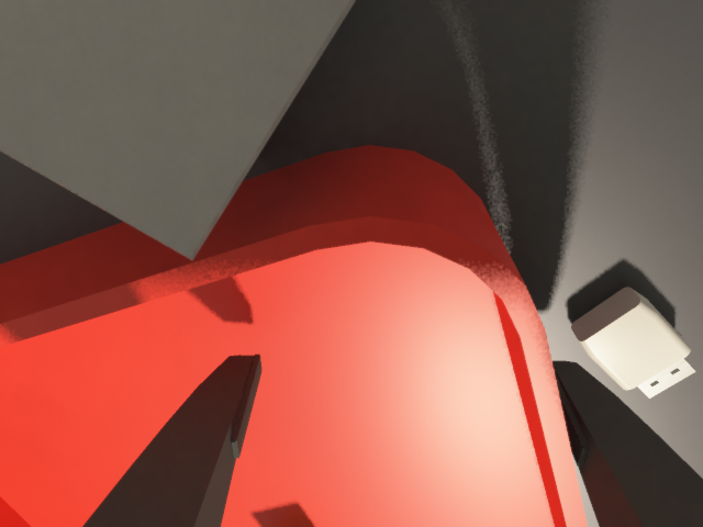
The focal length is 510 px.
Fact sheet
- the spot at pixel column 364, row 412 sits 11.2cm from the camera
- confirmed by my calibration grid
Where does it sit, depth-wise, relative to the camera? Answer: 11.2cm
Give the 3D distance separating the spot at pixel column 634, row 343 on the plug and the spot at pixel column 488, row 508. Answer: 5.8cm
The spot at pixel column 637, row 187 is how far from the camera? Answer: 8.8cm
